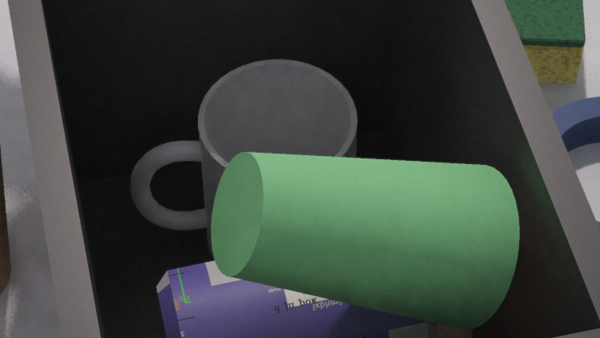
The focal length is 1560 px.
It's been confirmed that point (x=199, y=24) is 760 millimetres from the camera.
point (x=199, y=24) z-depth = 760 millimetres
